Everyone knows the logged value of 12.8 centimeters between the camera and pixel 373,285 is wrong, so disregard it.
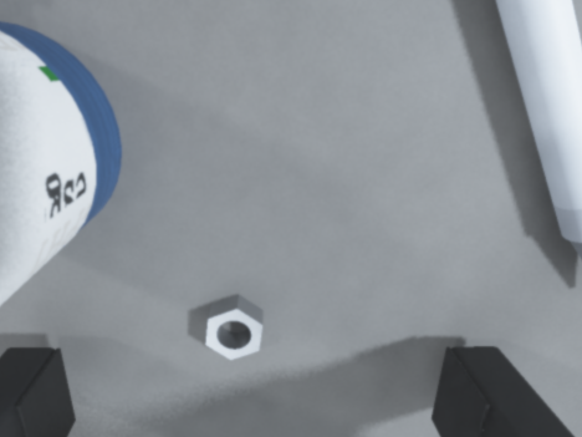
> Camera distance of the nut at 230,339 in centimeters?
10.2 centimeters
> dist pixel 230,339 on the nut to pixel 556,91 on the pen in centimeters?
8.4 centimeters
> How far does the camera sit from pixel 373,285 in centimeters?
10.2 centimeters
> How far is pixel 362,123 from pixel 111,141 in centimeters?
5.1 centimeters
